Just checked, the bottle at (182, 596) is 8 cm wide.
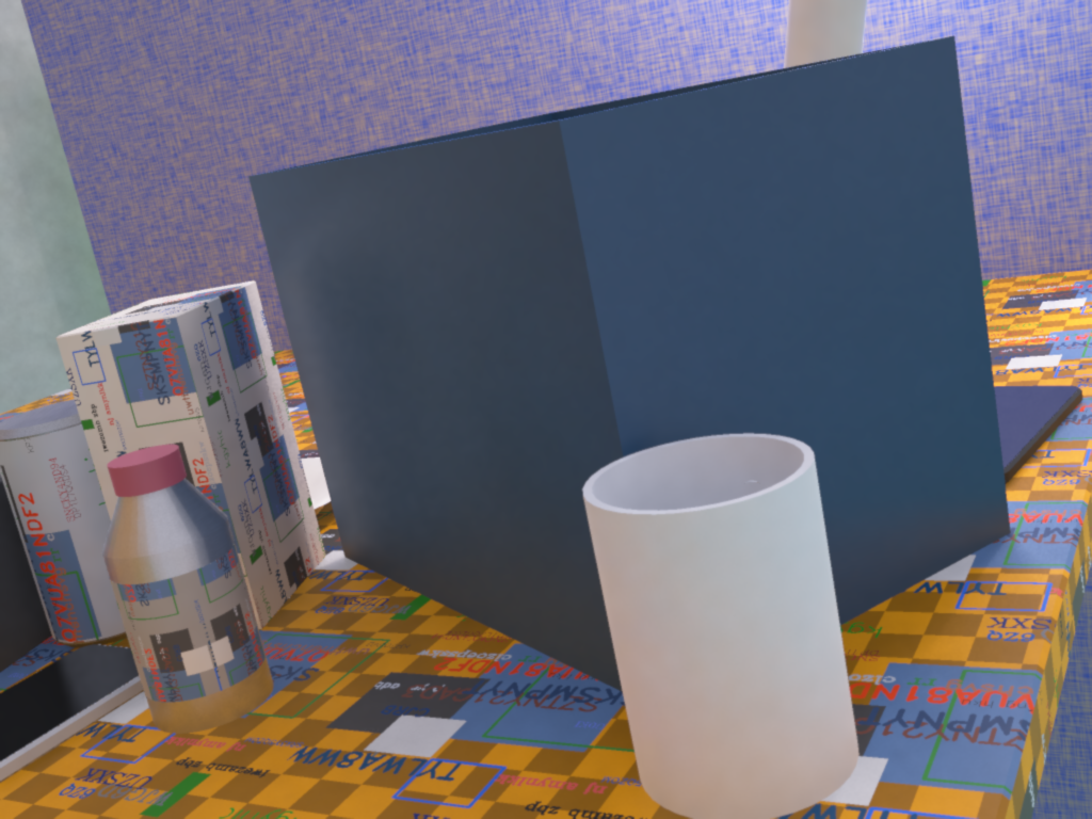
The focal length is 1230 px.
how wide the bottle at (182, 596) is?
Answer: 8 cm
